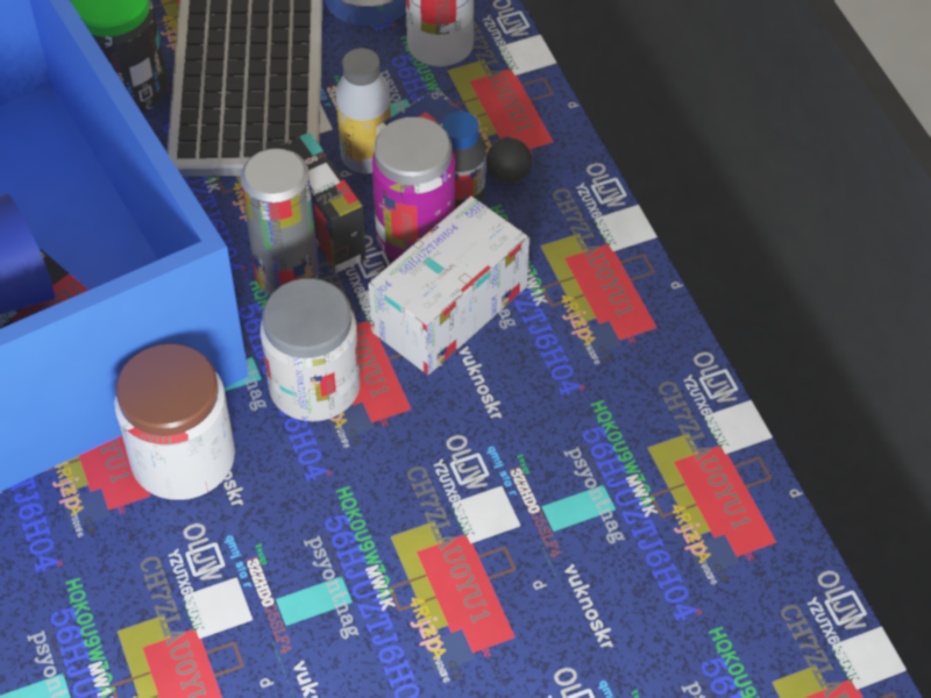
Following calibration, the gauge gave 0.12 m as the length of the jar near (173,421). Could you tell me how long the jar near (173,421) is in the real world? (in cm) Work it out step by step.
Real size ~ 12.0 cm, as given
Answer: 12.0 cm
